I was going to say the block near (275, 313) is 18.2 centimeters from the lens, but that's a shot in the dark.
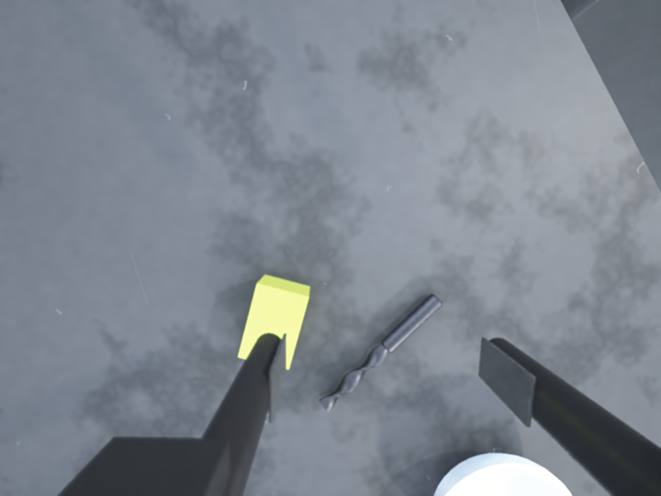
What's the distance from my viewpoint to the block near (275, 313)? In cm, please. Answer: 14.7 centimeters
